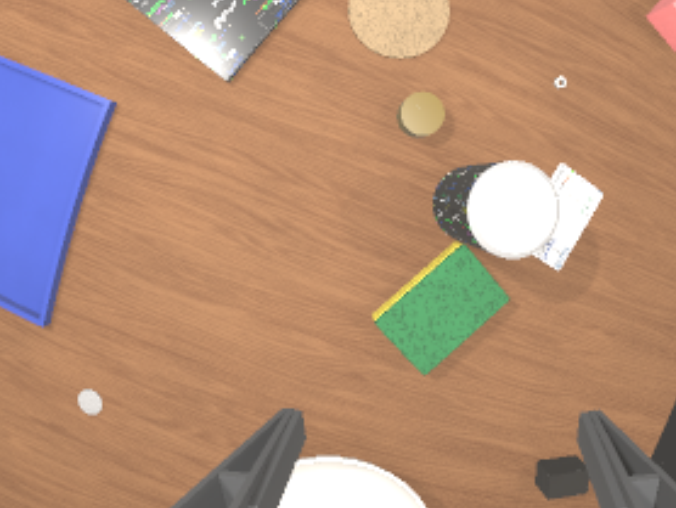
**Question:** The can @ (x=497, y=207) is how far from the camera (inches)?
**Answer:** 13.9 inches

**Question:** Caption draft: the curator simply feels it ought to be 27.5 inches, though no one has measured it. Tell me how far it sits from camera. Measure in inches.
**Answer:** 13.9 inches

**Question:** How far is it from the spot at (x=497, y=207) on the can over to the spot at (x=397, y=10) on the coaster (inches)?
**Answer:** 8.3 inches

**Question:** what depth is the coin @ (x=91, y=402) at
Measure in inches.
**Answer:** 19 inches

